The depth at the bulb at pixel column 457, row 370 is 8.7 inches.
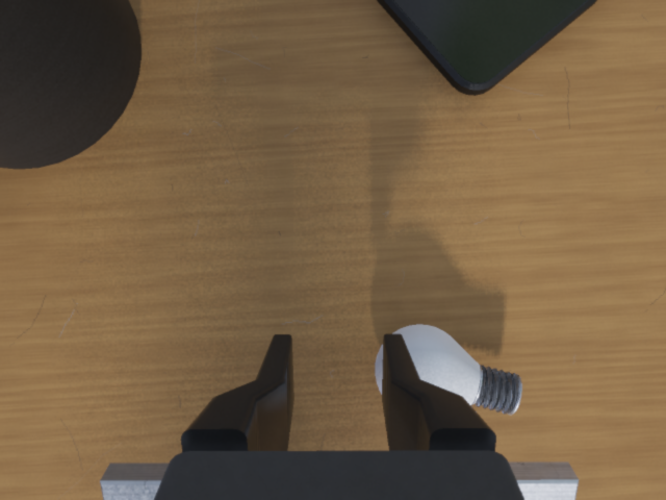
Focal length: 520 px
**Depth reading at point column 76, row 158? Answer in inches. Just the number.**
10.6

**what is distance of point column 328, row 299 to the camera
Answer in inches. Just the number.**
10.3

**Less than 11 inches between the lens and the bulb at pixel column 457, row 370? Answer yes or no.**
Yes.

